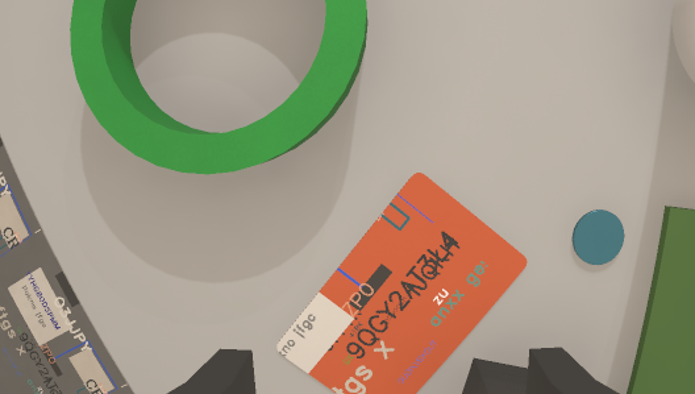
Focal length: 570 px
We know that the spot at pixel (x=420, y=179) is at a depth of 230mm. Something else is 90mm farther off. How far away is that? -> Going by the figure you gave, it's 320mm.
